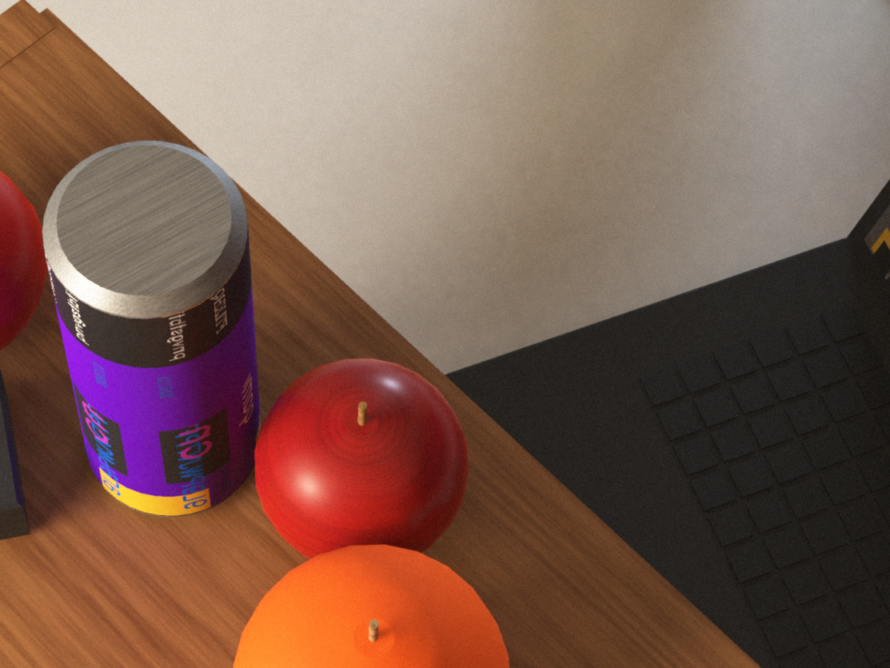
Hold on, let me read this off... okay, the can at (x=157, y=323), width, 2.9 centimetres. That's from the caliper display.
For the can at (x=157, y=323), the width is 2.9 centimetres.
